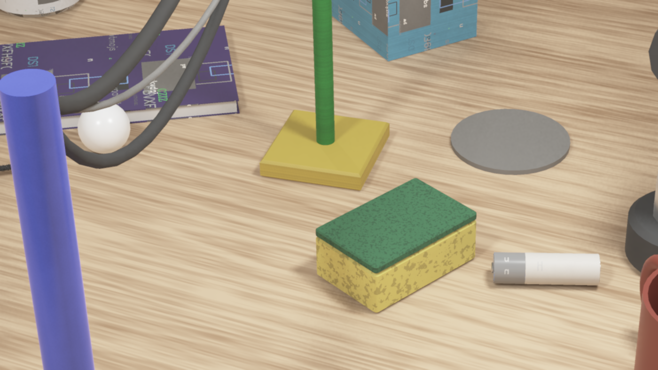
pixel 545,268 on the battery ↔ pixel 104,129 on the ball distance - 36 cm
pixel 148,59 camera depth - 129 cm
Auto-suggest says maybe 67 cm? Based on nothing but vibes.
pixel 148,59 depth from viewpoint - 129 cm
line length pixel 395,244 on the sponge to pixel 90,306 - 21 cm
